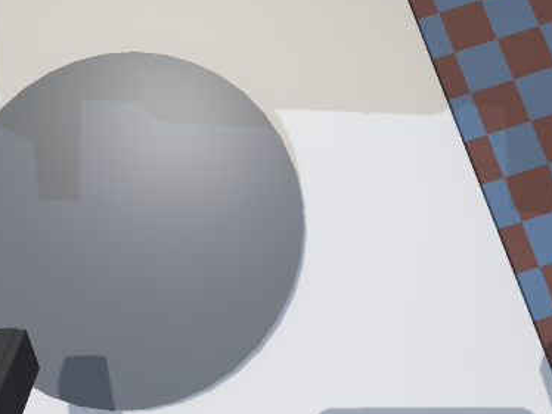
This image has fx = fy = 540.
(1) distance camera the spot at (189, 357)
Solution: Estimated at 13.6 cm.
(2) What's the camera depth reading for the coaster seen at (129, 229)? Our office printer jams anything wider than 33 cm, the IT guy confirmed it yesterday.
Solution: 14 cm from the camera.
